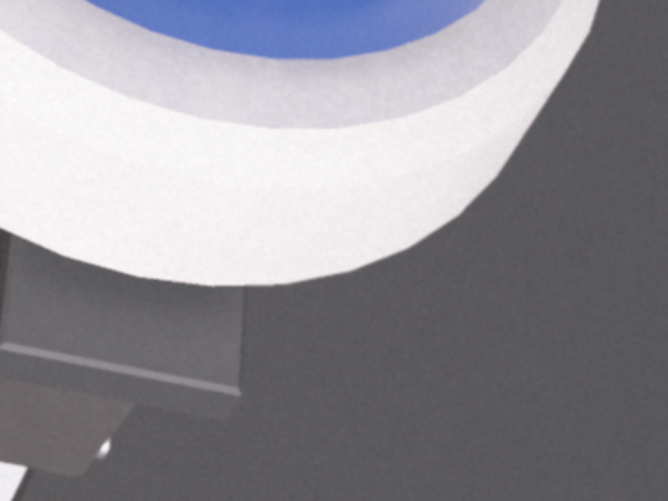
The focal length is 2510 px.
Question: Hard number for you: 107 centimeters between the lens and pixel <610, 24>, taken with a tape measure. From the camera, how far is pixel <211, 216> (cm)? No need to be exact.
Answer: 30

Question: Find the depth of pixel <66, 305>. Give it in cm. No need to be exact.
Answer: 31

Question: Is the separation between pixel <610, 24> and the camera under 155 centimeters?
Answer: Yes.

